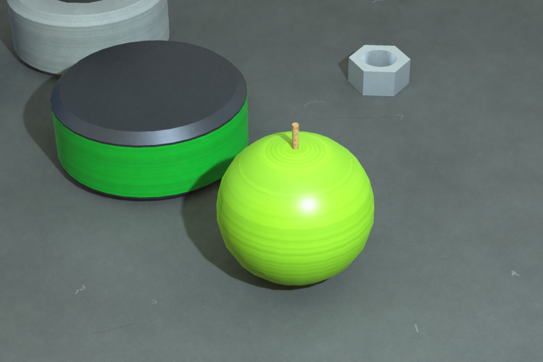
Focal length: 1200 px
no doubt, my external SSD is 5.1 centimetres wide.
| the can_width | 8.2 centimetres |
